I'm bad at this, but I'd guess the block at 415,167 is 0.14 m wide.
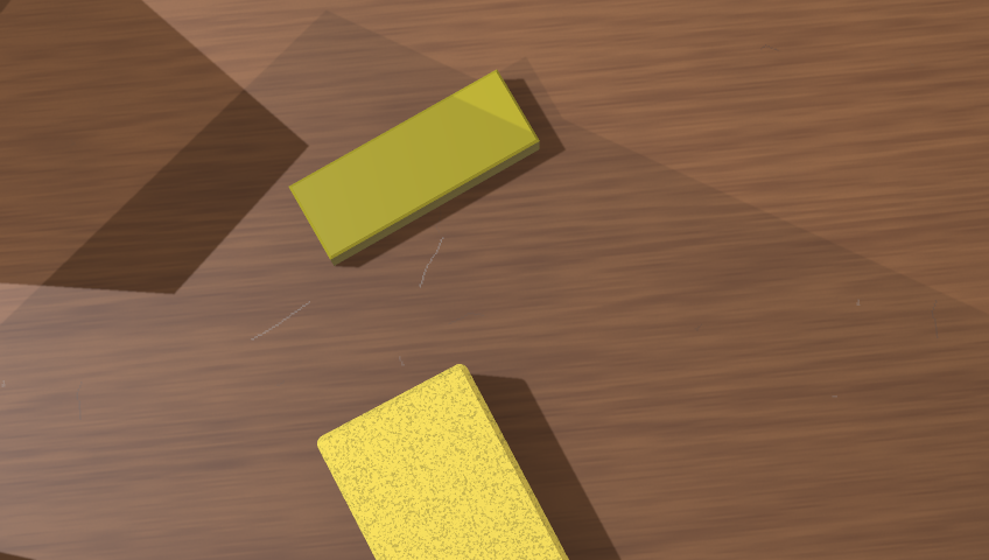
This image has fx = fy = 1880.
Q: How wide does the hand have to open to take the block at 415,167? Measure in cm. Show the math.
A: Depth ≈ 65.6 cm
Endpoints: (393, 127), (437, 205)
Apparent size = sqrt((437 - 393)^2 + (205 - 127)^2) = 90 px
Actual size = depth * apparent size / focal length = 65.6 * 90 / 1880 = 3.1 cm
